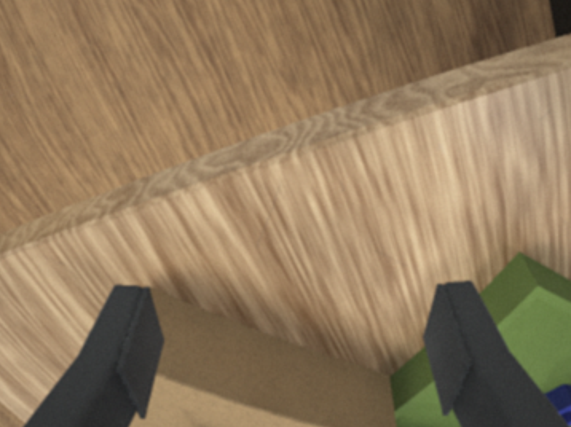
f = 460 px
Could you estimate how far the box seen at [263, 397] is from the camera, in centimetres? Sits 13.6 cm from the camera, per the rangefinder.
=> 13.6
